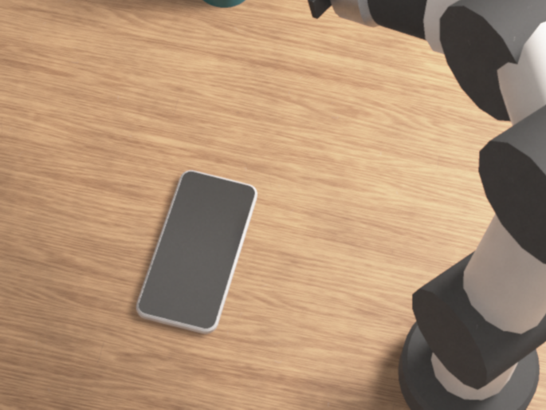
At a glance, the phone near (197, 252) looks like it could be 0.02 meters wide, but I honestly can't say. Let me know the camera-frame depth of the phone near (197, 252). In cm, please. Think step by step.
Real size ~ 7.2 cm
Edges: (158, 239), (236, 263)
Apparent size = sqrt((236 - 158)**2 + (263 - 239)**2) = 82 px
Focal length ~ 1420 px
Depth = focal length * real size / apparent size = 1420 * 7.2 / 82 = 124.7 cm
